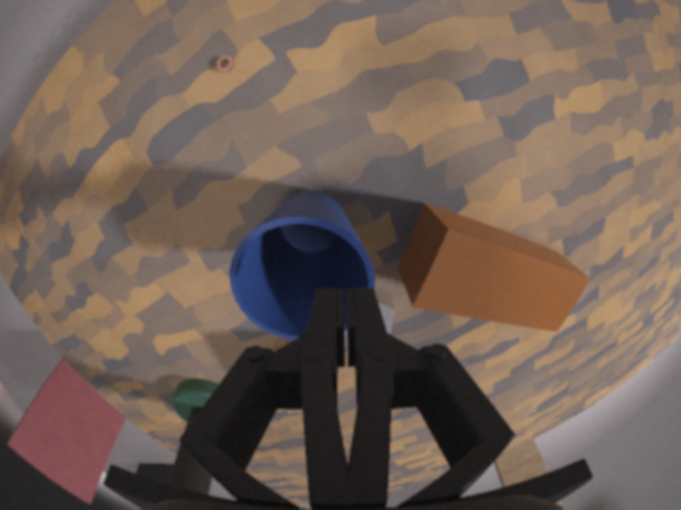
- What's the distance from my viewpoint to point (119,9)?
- 4.7 in.
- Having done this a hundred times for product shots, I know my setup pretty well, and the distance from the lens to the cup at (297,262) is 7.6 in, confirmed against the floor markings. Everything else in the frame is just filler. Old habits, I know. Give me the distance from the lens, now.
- According to the information above, 7.6 in.
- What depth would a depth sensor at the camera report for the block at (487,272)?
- Depth: 6.6 in.
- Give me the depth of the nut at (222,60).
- That's 5.7 in.
